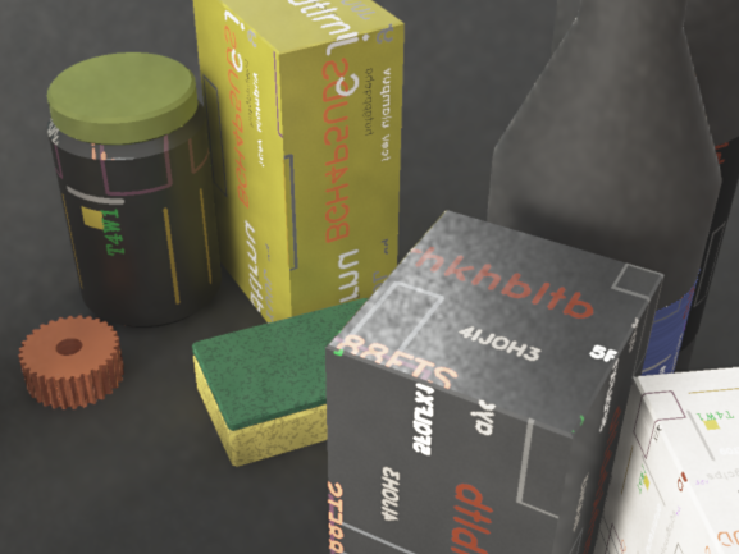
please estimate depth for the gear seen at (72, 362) 0.535 meters
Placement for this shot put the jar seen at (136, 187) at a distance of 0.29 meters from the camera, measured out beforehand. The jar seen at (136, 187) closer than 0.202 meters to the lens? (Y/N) N
